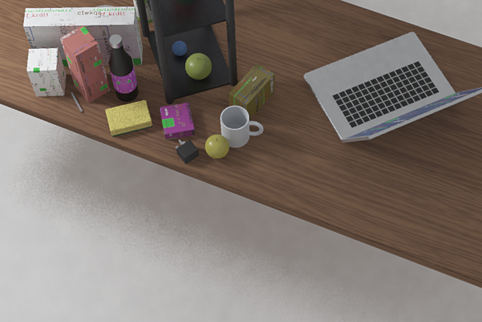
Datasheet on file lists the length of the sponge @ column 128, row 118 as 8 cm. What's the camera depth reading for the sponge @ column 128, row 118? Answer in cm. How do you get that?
Actual size ≈ 8.0 cm (given)
Opposite edges: (108, 123), (148, 113)
Size in pixels = √((148 - 108)² + (123 - 113)²) = 41 px
Focal length ≈ 960 px
Depth = focal length · actual size / size in pixels = 960 · 8.0 / 41 = 187.3 cm
